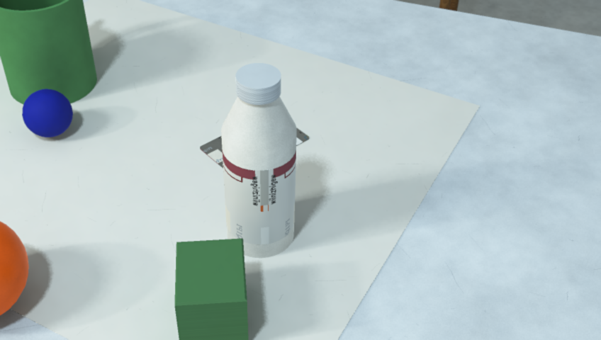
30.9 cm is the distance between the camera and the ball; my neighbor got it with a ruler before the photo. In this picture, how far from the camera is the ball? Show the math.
Depth ≈ 30.9 cm (given)
There's nothing to calculate: the depth is 30.9 cm.
